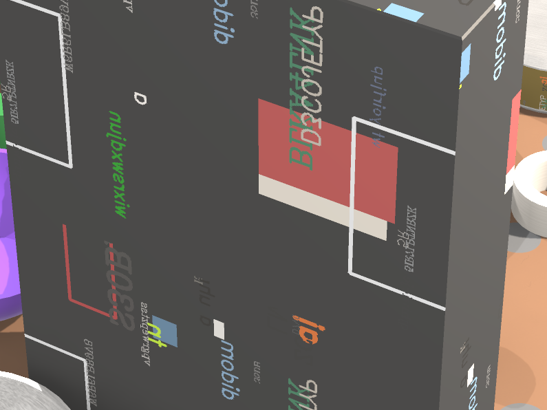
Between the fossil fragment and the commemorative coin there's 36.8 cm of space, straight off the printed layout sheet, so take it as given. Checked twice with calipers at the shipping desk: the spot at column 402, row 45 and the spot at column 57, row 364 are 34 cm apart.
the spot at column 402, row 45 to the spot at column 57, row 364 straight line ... 34 cm
